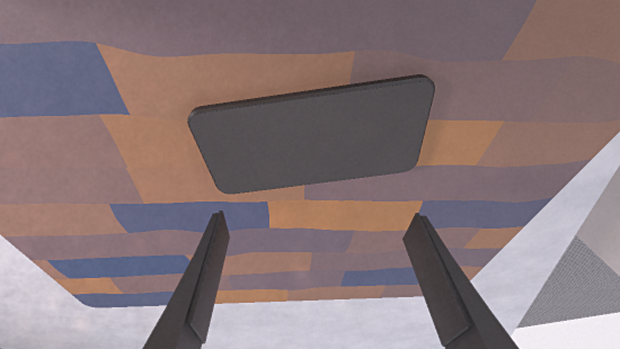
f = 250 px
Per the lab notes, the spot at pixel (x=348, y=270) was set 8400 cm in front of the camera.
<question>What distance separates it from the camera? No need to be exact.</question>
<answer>Roughly 32 cm. The 8400 cm figure must have the wrong number or unit.</answer>
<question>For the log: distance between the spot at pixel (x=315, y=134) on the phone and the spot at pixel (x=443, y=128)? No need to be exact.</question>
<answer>Close to 9 cm.</answer>
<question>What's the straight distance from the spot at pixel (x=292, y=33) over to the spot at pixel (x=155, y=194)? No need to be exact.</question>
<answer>The distance is about 17 cm.</answer>
